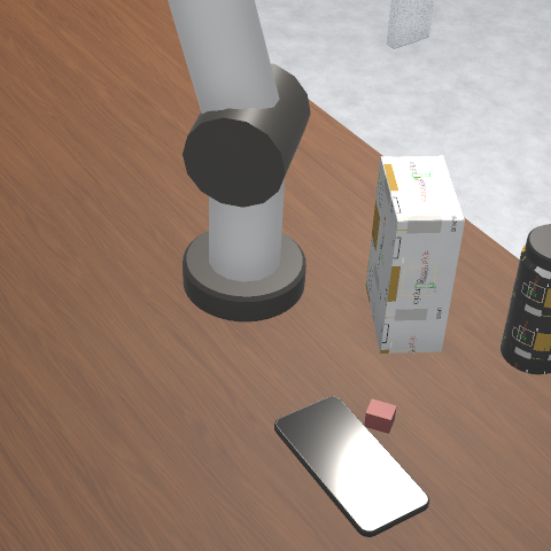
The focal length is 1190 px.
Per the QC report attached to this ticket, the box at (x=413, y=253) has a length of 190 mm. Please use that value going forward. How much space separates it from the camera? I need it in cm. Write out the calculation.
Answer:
Physical size = 19.0 cm (as stated)
Opposite edges: (403, 352), (426, 157)
Size in pixels = sqrt((426 - 403)^2 + (352 - 157)^2) = 196 px
Depth = focal length * physical size / size in pixels = 1190 * 19.0 / 196 = 115.4 cm
